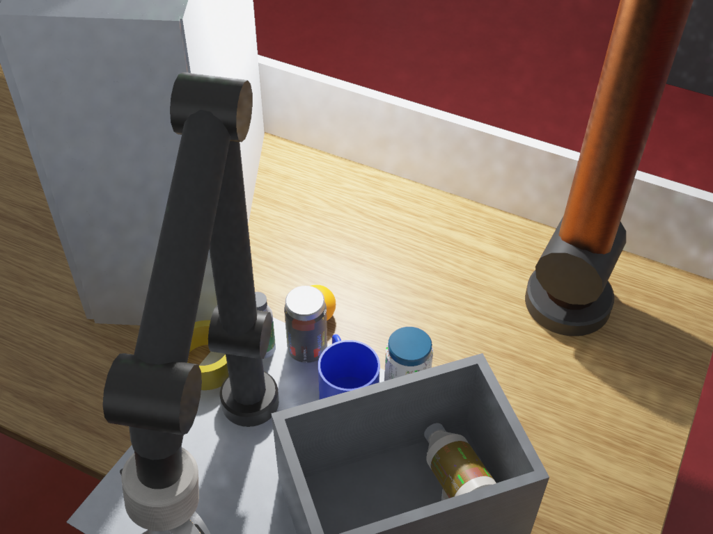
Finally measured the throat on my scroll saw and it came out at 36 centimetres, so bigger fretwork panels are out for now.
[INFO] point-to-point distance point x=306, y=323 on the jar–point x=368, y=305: 18.7 centimetres
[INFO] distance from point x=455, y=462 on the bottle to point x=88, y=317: 65.8 centimetres
